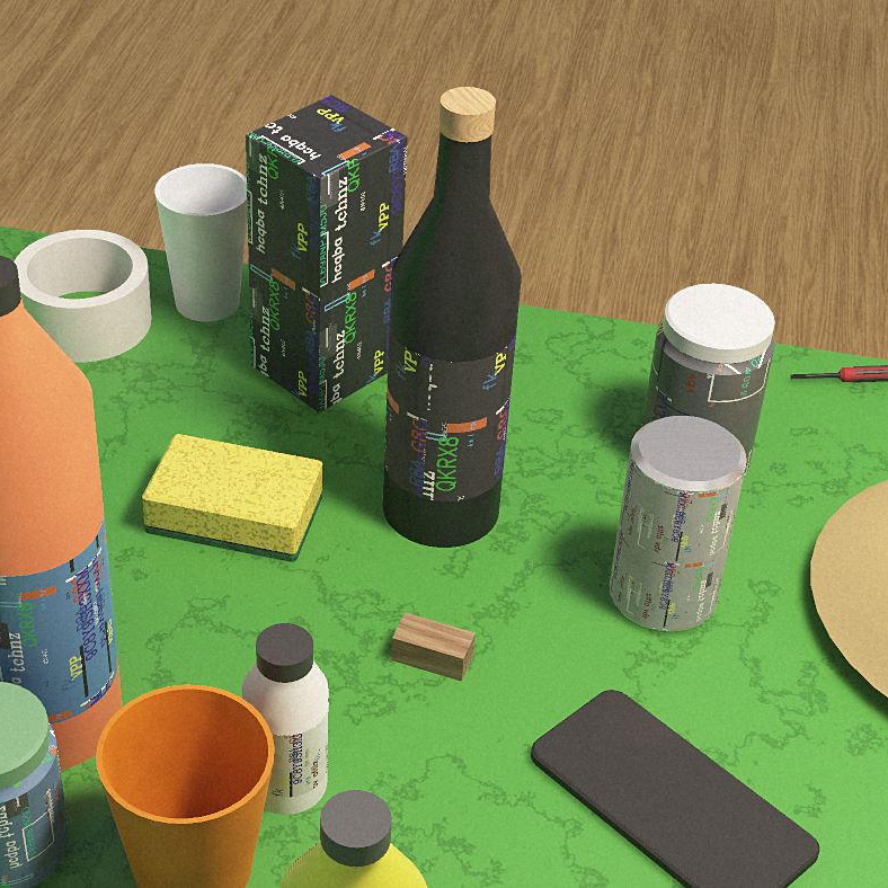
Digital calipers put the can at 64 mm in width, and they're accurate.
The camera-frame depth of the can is 1050 mm.
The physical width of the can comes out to 64 mm.
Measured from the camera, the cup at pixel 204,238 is 1291 mm away.
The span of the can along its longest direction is 132 mm.
